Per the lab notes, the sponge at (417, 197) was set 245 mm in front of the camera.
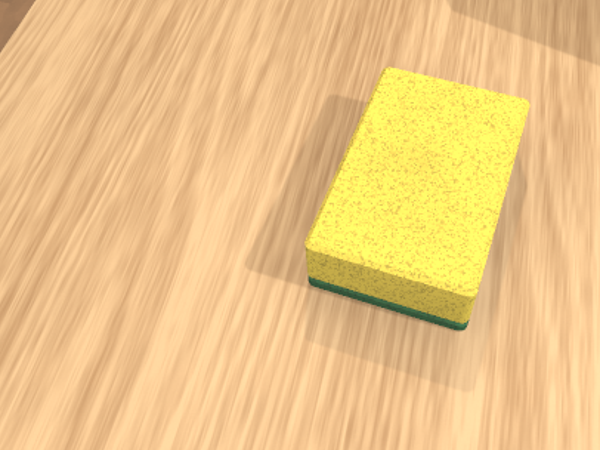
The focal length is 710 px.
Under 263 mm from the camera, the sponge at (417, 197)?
Yep
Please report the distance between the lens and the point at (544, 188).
278 mm
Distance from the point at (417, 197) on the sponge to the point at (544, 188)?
65 mm
